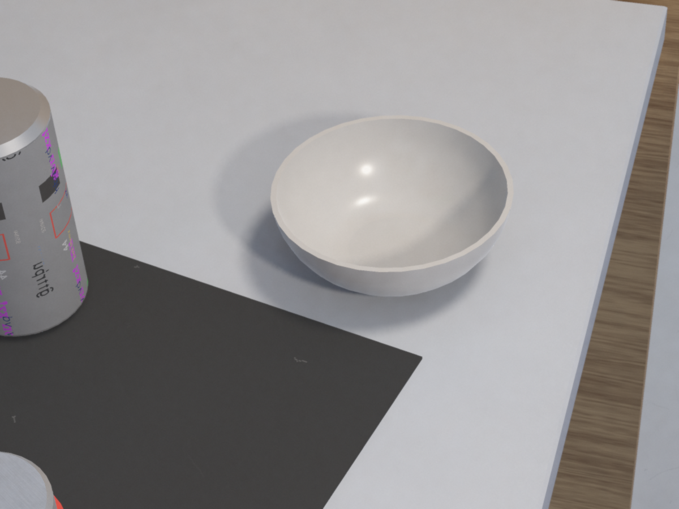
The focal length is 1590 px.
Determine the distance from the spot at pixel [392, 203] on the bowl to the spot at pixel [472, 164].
Approx. 5.1 centimetres
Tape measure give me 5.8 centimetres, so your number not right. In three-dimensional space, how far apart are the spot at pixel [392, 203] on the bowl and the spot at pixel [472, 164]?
5.8 centimetres
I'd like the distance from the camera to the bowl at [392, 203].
Approx. 99.6 centimetres
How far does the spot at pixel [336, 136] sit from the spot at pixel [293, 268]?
Approx. 8.8 centimetres
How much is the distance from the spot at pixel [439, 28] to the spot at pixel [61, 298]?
Approx. 37.4 centimetres
